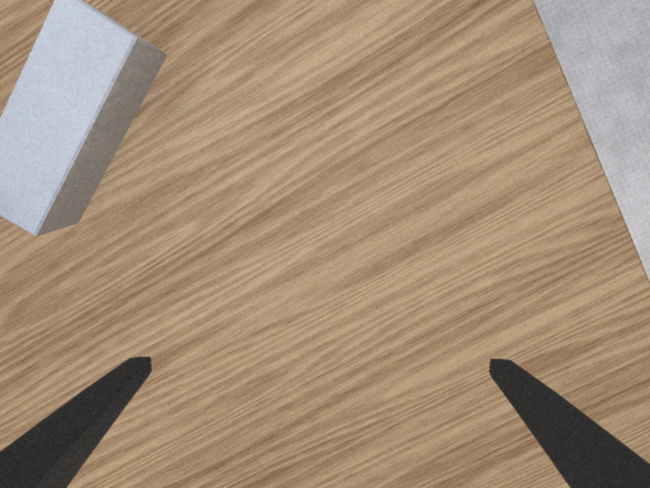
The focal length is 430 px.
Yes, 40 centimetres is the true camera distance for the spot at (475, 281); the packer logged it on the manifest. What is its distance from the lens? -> 40 centimetres
